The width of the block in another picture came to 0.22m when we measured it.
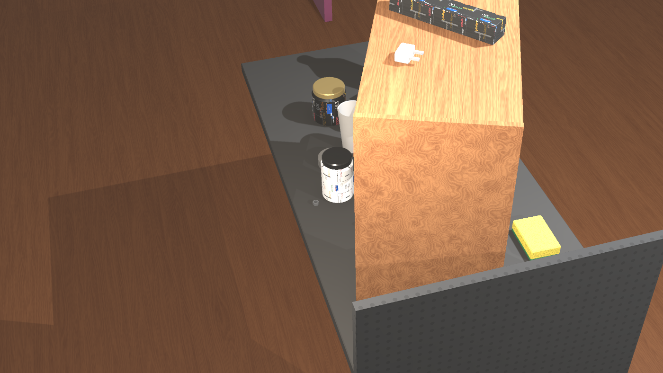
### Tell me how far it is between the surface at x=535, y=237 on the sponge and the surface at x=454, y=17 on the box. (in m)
0.51

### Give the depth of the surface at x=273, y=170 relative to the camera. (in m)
3.41

